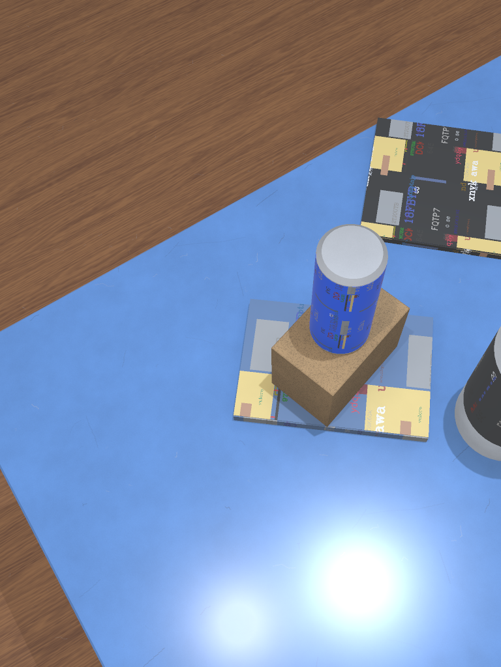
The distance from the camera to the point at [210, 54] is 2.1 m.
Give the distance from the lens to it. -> 2.1 m
